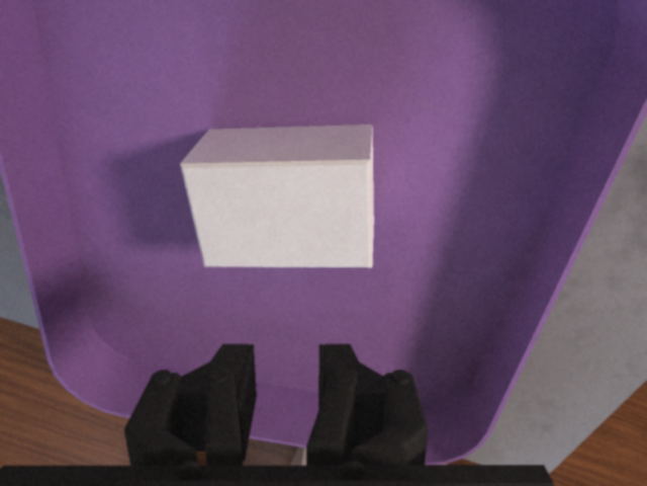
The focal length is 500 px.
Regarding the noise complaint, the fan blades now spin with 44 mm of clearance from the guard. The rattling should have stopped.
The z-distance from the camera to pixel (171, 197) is 242 mm.
